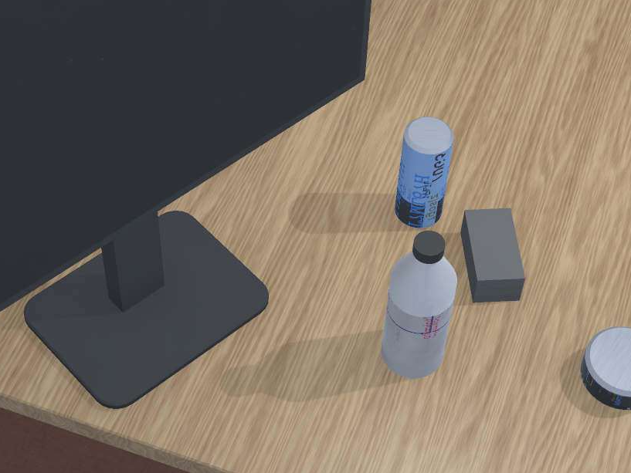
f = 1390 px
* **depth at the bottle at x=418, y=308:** 4.4 ft
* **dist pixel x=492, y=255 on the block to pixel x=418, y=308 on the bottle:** 0.6 ft
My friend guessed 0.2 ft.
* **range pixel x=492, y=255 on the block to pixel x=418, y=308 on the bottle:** 0.6 ft
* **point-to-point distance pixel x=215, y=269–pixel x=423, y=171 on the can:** 0.8 ft
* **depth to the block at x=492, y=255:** 4.9 ft
